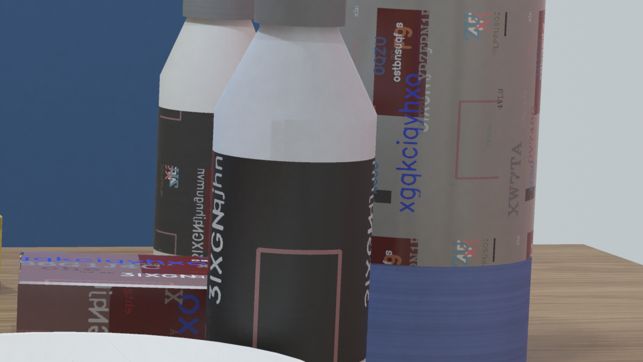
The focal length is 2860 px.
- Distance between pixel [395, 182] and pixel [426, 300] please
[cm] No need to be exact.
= 4
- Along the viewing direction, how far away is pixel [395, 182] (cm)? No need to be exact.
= 98
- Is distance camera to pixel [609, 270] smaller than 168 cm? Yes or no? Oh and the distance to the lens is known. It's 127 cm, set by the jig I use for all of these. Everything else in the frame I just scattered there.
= Yes.
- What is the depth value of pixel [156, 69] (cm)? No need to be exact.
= 162
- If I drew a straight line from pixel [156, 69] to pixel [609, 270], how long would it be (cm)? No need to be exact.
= 42
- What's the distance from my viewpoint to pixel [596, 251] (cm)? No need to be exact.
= 133
